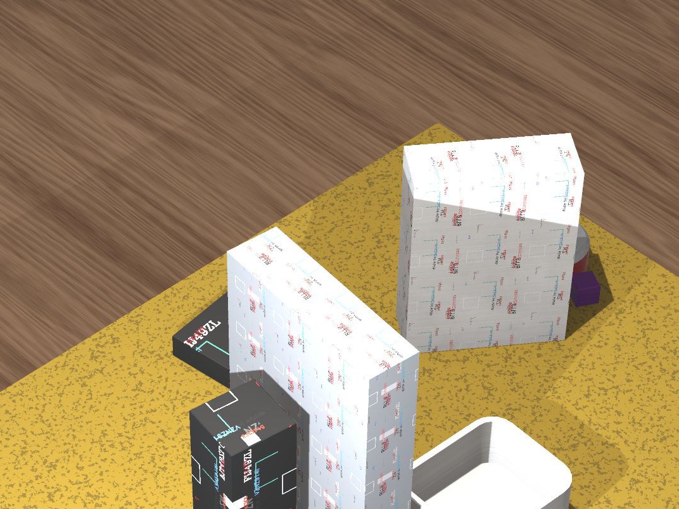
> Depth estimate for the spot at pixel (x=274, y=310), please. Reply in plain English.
1.93m or so.
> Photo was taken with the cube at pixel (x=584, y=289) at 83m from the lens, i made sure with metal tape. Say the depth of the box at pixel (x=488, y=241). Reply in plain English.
Roughly 2.17m.
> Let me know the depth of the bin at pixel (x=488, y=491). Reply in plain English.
Maybe 2.12m.
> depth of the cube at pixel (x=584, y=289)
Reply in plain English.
About 2.3m, going by the photo. Is 83m a typo?
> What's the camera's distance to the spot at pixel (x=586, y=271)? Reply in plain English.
Estimated at 2.31m.
